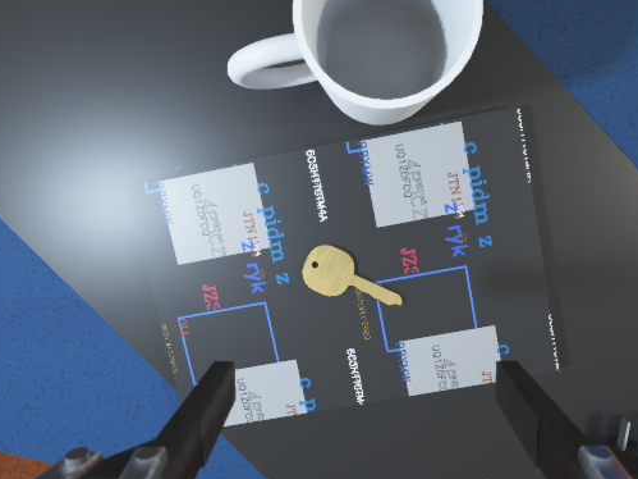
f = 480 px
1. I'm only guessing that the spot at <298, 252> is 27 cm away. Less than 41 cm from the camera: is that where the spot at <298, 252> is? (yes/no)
Yes.
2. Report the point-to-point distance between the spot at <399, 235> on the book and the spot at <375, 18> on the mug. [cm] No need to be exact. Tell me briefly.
My estimate is 12 cm.
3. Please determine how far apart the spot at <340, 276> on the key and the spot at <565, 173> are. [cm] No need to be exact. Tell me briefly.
They're about 14 cm apart.
